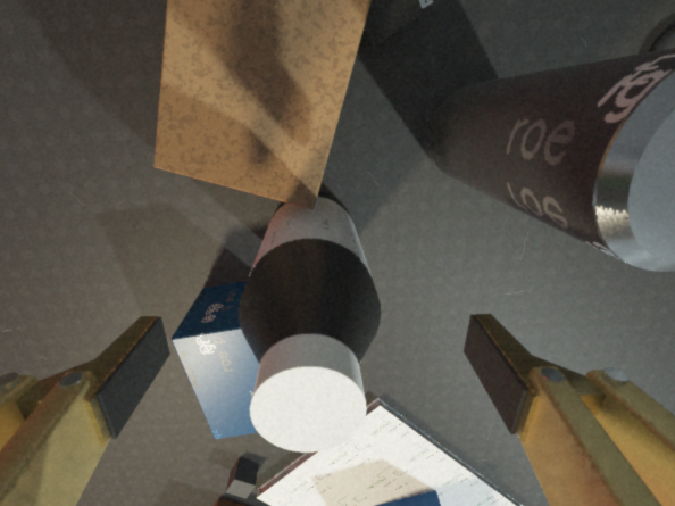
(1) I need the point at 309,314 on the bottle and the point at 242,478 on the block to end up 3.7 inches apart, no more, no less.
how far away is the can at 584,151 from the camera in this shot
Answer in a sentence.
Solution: The depth is 3.3 inches.
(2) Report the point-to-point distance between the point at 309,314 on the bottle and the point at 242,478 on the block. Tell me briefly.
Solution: Around 10.3 inches.
